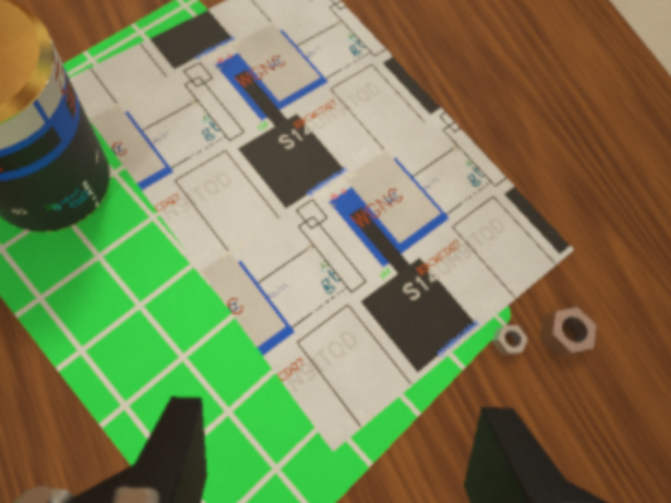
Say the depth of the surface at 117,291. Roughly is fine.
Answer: 28 cm
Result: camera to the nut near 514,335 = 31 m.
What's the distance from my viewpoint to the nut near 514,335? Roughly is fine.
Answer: That 31 m doesn't fit this picture. I'd estimate 31 cm.
